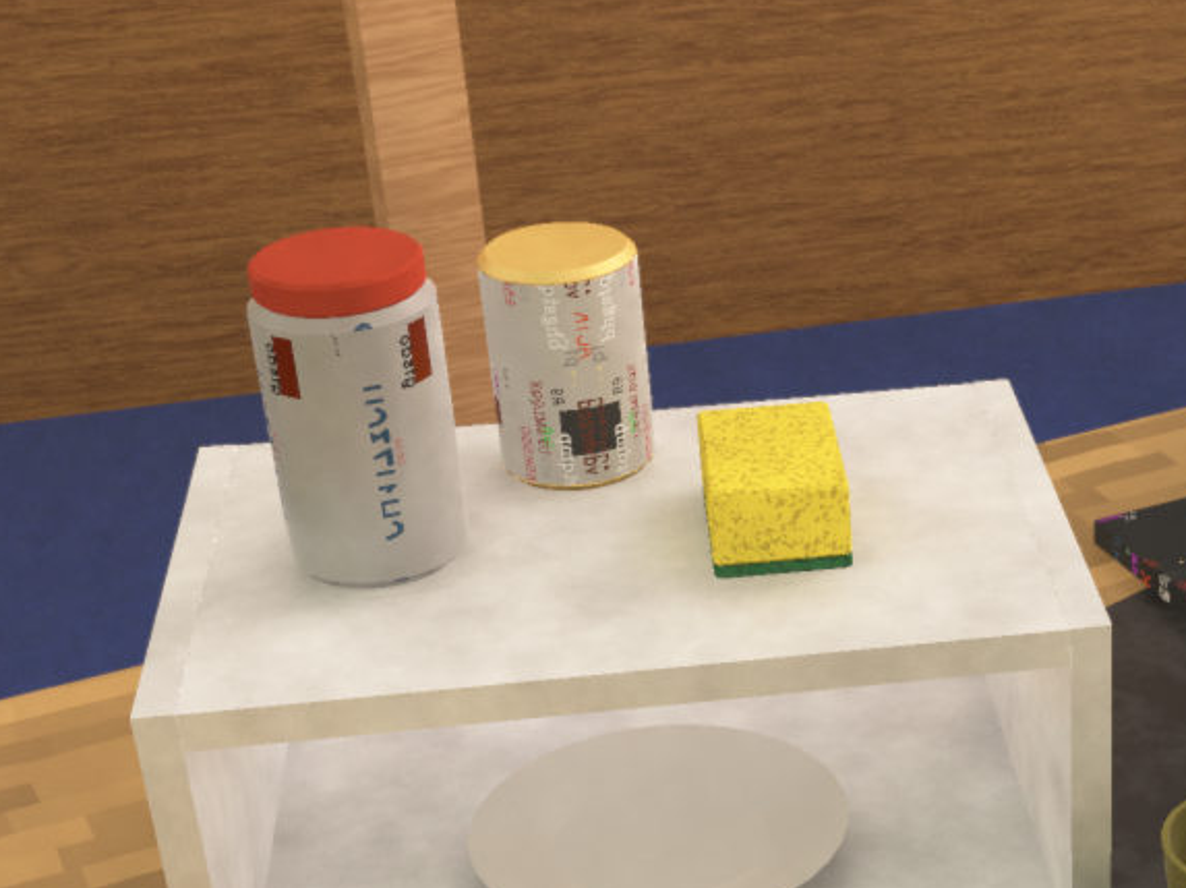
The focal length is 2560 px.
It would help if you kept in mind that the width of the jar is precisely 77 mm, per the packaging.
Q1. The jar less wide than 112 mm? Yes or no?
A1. yes

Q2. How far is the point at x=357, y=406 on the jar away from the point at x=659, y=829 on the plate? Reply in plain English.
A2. Straight-line distance, the point at x=357, y=406 on the jar to the point at x=659, y=829 on the plate: 275 mm.

